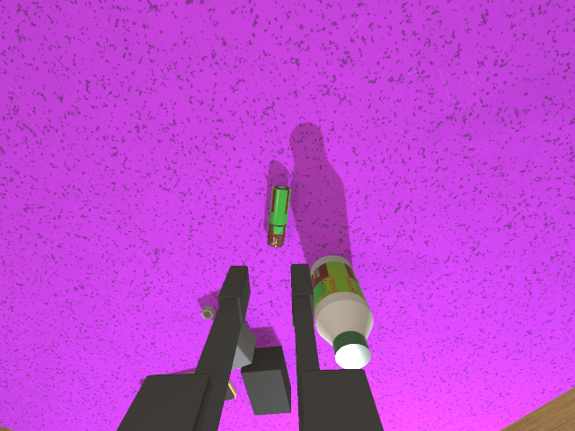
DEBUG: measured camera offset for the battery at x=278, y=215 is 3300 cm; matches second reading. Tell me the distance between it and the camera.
3300 cm can't be right. It looks like about 26 cm.
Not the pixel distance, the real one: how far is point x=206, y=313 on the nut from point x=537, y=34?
47.7 cm
